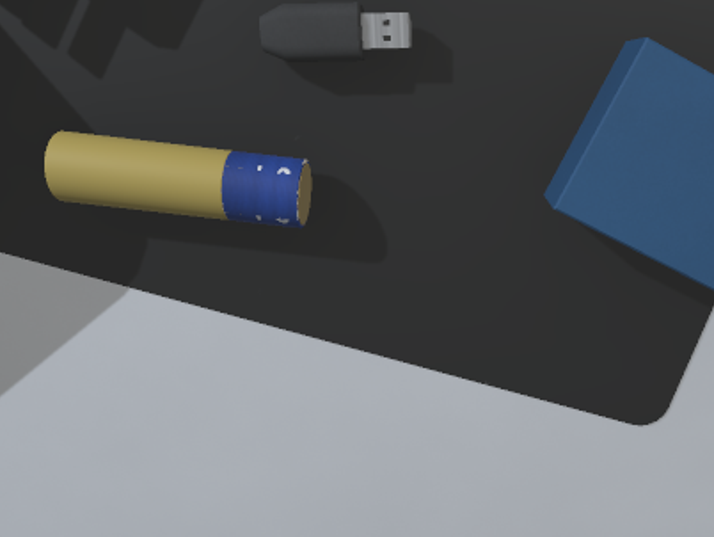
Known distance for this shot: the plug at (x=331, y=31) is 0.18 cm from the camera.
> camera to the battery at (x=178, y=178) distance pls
0.192 m
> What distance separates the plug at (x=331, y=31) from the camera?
0.18 cm can't be right. It looks like about 0.184 m.
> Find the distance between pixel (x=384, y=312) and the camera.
0.212 m
